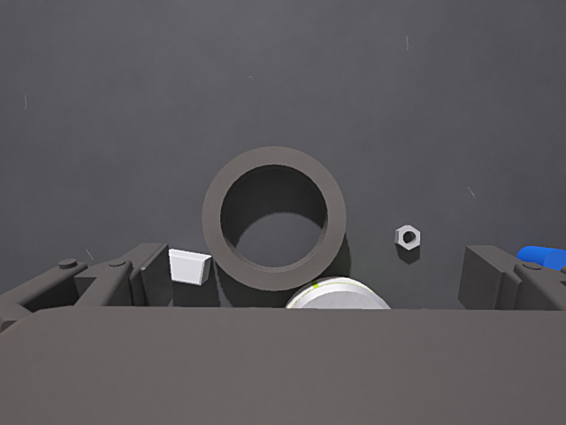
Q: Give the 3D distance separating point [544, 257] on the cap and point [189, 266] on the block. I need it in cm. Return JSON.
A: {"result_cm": 24.8}
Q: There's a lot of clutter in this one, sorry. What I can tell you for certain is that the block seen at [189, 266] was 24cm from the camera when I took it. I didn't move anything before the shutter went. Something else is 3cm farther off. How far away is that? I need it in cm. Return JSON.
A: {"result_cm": 27}
